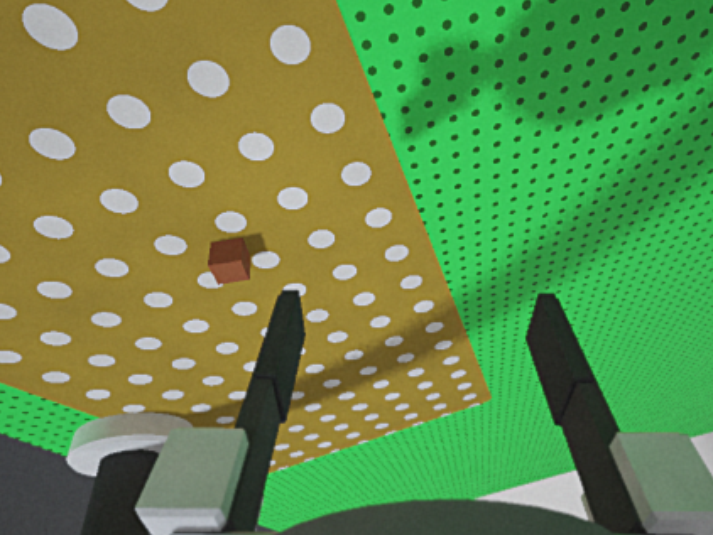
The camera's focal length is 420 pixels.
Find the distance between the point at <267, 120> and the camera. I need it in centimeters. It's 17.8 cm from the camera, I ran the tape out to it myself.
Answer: 17.8
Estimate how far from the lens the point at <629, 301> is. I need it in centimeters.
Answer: 36
